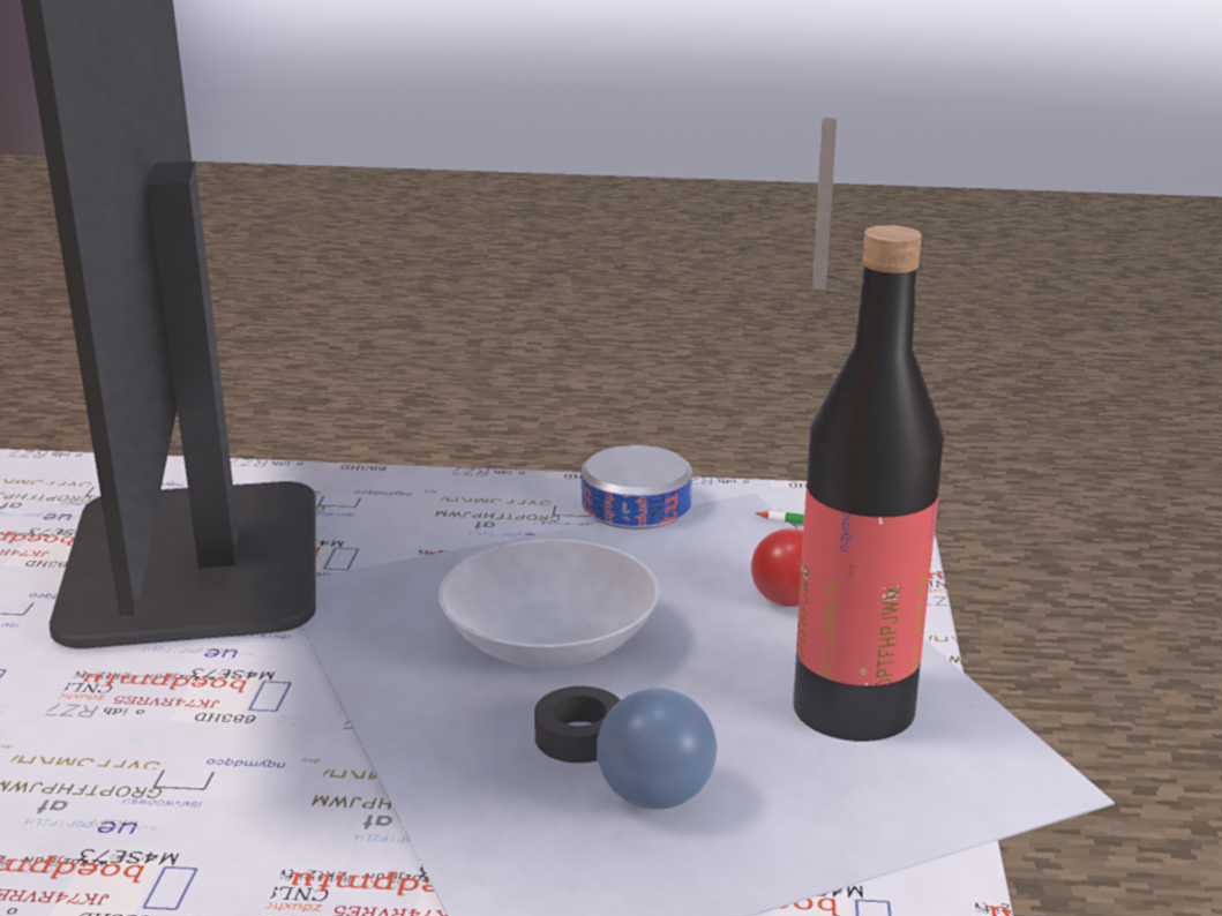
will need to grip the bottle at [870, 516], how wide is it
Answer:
around 7.4 cm
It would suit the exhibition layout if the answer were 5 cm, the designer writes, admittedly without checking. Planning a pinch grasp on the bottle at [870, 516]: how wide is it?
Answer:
around 7.4 cm
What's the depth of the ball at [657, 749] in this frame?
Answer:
around 84.4 cm
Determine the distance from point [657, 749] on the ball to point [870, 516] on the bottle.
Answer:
around 17.5 cm
